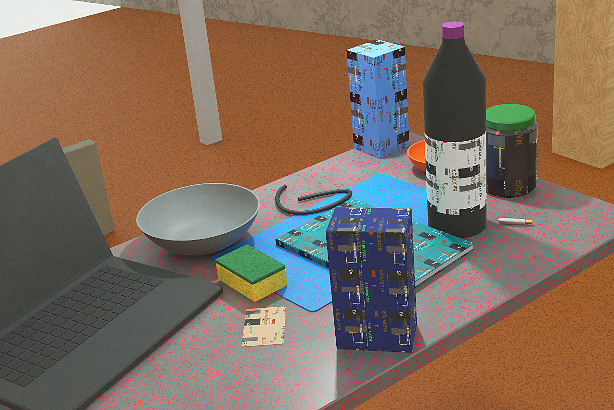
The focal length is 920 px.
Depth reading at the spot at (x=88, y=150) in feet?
9.9

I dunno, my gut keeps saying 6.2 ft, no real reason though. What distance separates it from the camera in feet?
9.9

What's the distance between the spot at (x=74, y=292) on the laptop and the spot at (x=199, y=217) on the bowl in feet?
0.8

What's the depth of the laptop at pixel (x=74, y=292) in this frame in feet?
4.3

